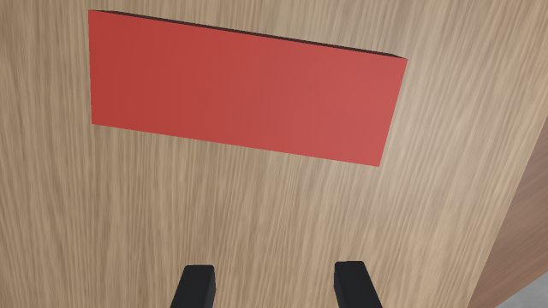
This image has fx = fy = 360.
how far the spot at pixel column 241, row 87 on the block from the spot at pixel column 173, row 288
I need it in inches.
6.2 in

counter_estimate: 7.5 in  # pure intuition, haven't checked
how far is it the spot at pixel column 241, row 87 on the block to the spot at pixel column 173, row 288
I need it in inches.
6.2 in

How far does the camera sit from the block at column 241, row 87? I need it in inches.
6.8 in

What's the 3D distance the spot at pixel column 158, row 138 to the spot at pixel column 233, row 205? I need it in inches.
2.4 in

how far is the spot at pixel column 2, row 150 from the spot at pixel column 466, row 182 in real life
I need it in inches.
11 in

